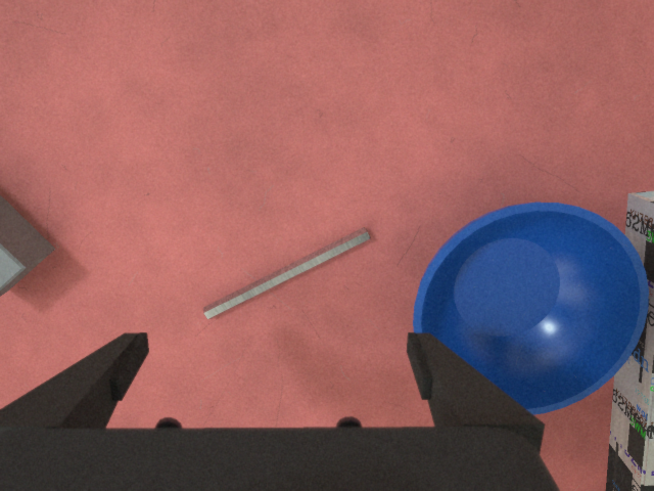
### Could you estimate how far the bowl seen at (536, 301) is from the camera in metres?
0.216m.

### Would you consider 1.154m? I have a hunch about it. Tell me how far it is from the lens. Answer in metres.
0.216m.

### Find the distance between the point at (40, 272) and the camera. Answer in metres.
0.216m.

